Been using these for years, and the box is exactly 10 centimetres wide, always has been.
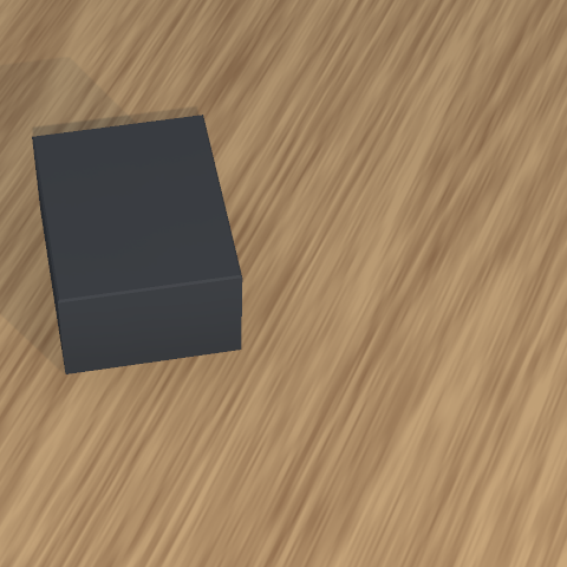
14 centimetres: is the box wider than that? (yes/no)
No
